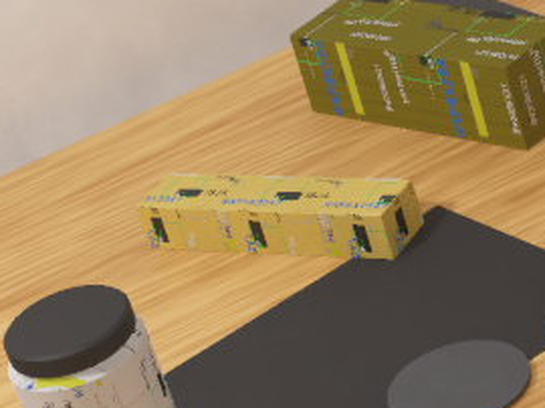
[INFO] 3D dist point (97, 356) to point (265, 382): 19 cm
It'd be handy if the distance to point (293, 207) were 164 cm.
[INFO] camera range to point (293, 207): 156 cm
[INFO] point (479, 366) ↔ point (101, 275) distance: 35 cm
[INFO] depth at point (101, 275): 163 cm
